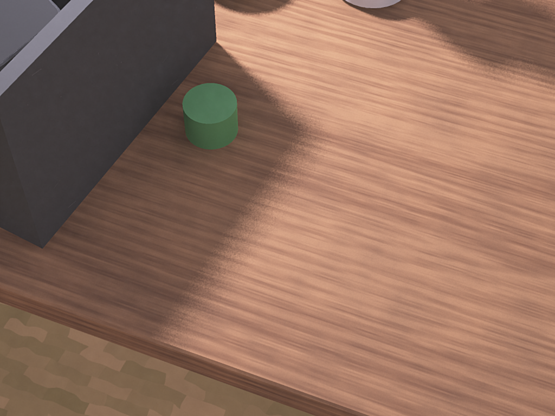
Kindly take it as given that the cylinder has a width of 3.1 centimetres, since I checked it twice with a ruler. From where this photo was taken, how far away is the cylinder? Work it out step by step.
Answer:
Actual size ≈ 3.1 cm, as given
Endpoints: (183, 117), (236, 115)
Apparent size = √((236 − 183)² + (117 − 115)²) = 53 px
Focal length ≈ 1030 px
Depth = focal length × actual size ÷ apparent size = 1030 × 3.1 ÷ 53 = 60.2 cm
